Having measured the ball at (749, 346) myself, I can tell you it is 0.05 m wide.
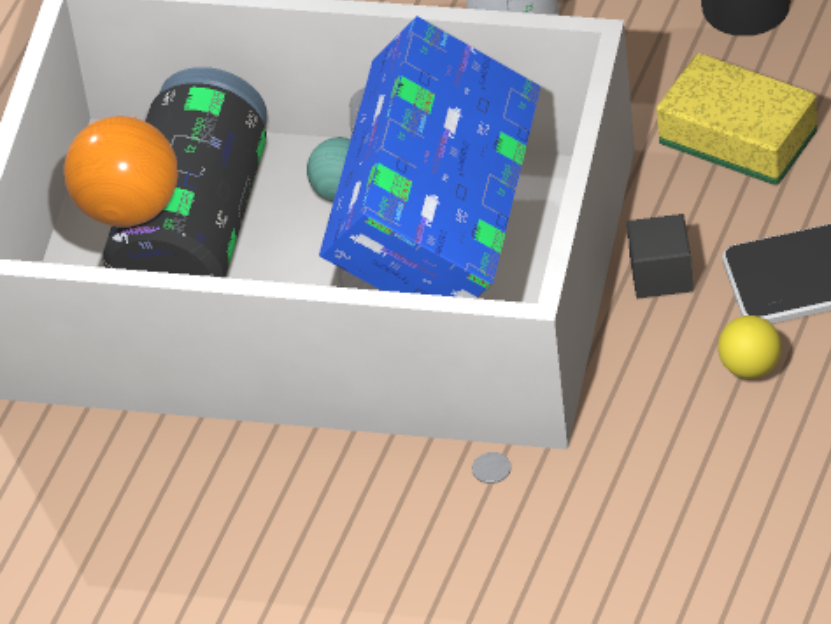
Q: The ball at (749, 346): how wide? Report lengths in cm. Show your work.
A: Actual size = 5.0 cm (as stated)
Answer: 5.0 cm
